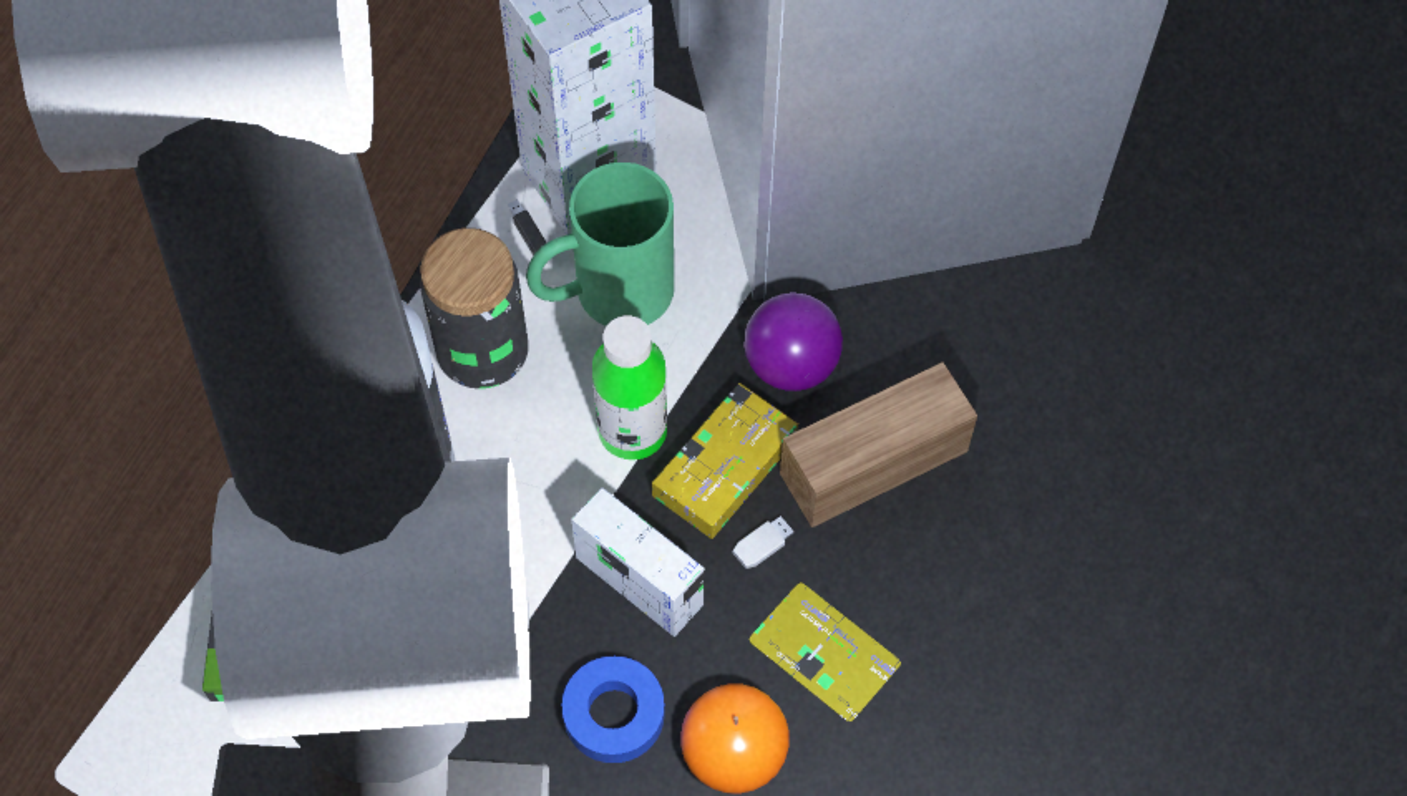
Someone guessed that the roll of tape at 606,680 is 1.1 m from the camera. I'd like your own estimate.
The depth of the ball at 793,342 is 1.39 m.
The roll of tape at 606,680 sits 1.33 m from the camera.
